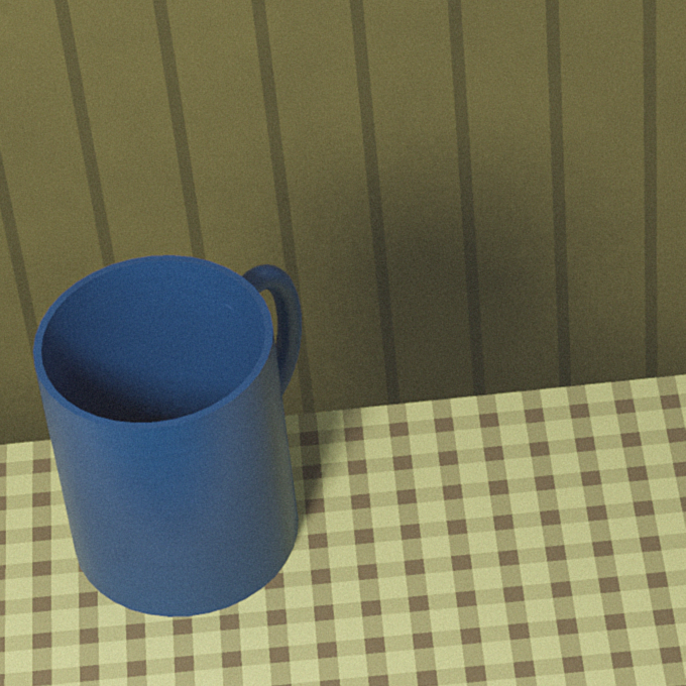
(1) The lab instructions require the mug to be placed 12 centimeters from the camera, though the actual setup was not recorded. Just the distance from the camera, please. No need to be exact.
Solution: roughly 114 centimeters
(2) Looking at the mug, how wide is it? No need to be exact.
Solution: roughly 9 centimeters
